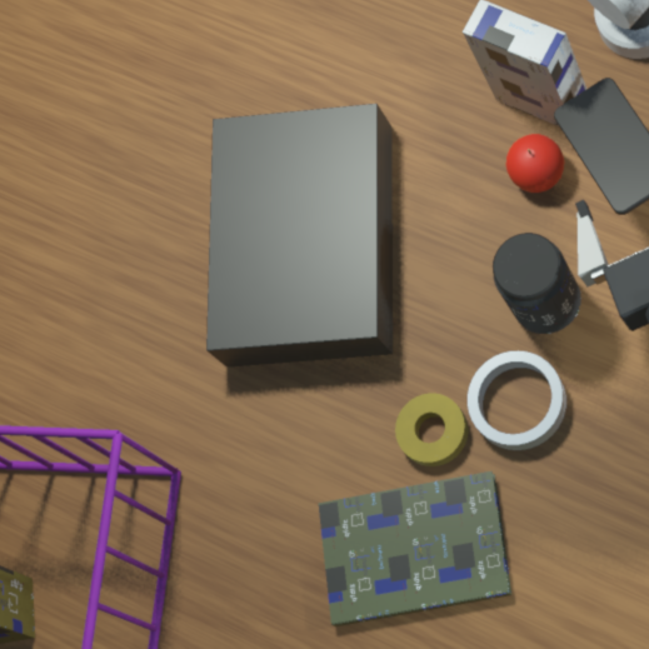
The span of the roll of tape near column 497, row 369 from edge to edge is 0.1 meters.
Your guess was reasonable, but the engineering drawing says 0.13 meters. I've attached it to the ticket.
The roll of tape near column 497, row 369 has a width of 0.13 meters.
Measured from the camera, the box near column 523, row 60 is 2.54 meters away.
